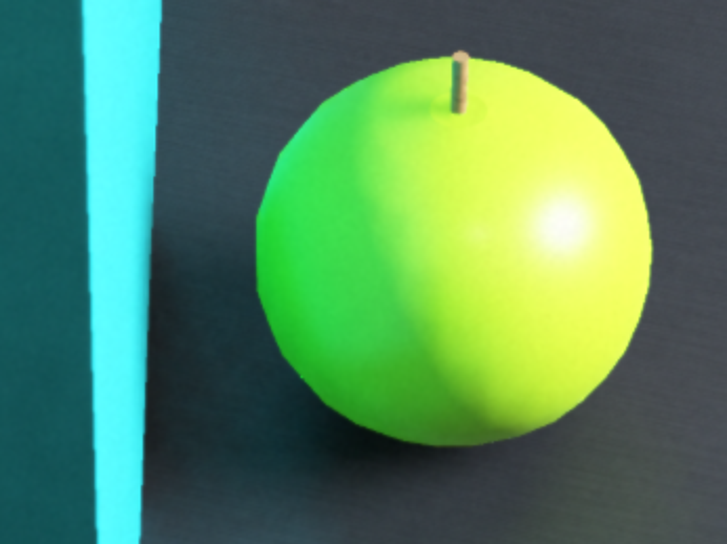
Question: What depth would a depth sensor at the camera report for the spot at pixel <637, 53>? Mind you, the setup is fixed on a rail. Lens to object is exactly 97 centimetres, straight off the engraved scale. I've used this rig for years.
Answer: According to the information above, 97 centimetres.

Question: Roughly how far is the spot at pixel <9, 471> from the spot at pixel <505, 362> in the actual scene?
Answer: I get 20 centimetres.

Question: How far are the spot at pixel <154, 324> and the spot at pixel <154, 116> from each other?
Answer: 6 centimetres

